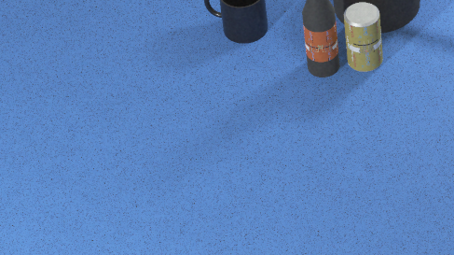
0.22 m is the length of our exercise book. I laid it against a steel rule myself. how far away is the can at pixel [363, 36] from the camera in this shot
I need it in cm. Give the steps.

True size ≈ 13.1 cm
Edge pixels: (360, 3), (366, 71)
Size in pixels = √((366 − 360)² + (71 − 3)²) = 68 px
Focal length ≈ 2630 px
Depth = focal length × true size ÷ size in pixels = 2630 × 13.1 ÷ 68 = 506.7 cm
